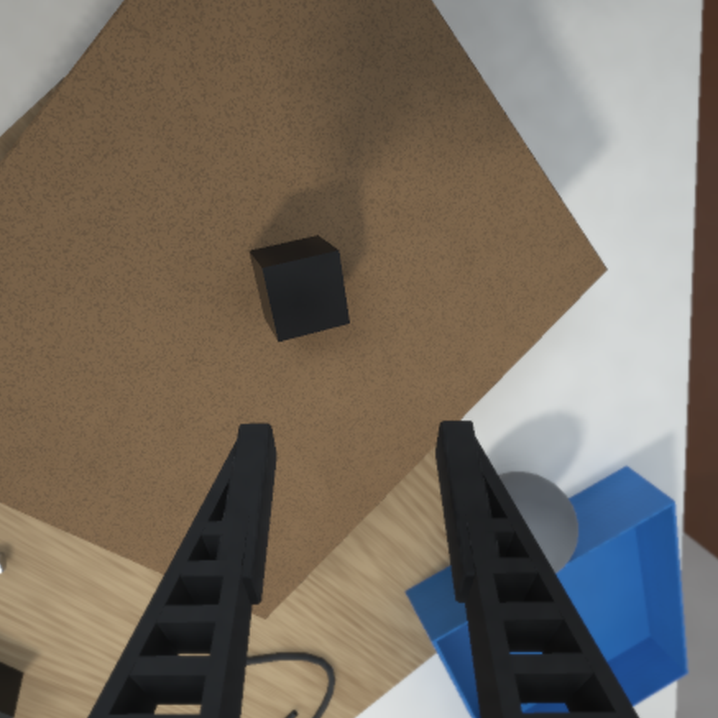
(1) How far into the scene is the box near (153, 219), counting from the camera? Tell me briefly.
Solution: About 0.176 m.
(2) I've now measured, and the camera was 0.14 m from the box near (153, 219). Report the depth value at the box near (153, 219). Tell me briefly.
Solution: Based on your figure, 0.14 m.
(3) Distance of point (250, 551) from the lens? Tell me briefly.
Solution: The depth is 0.082 m.
